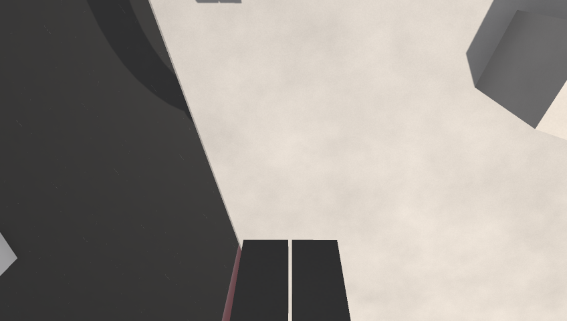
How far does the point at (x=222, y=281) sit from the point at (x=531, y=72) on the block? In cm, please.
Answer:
145.1
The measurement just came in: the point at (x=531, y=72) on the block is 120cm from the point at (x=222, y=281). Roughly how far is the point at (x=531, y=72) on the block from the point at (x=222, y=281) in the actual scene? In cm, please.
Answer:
120
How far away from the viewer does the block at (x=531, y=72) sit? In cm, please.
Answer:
19.4
